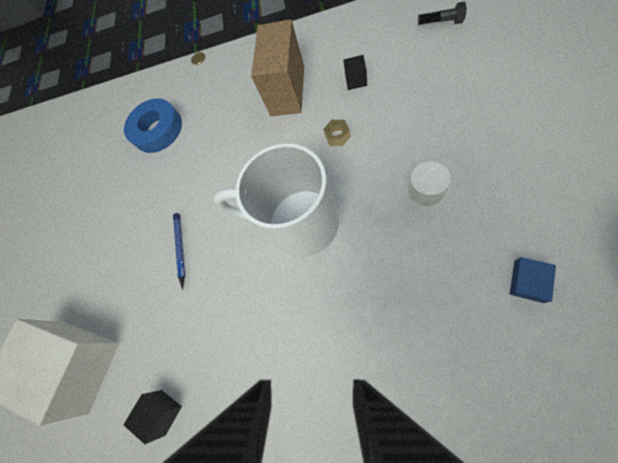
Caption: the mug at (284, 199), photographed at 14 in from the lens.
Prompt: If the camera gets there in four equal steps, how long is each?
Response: It works out to 3.5 in.

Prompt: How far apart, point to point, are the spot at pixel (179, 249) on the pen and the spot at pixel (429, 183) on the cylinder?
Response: Straight line: 11.1 in.

